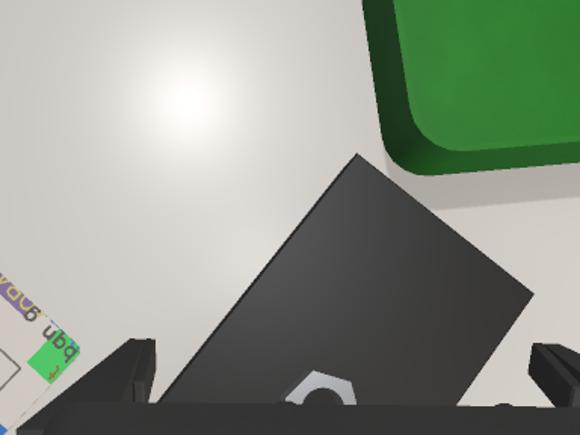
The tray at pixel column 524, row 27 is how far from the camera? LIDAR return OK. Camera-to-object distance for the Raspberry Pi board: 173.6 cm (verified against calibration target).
~34.2 cm.
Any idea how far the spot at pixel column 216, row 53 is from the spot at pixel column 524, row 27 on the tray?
~14.7 cm.
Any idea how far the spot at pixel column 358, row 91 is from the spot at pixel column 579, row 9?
~11.7 cm.
